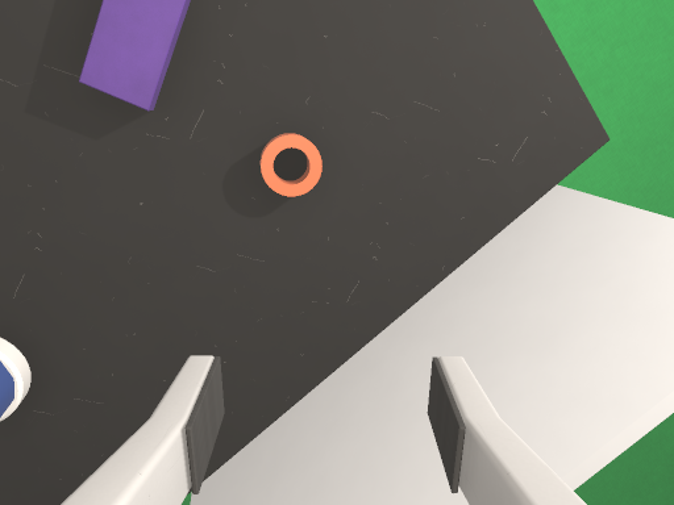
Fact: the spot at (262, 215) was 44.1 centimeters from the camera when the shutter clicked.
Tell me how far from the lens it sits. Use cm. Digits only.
44.1
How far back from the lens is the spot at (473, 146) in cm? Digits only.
45.7
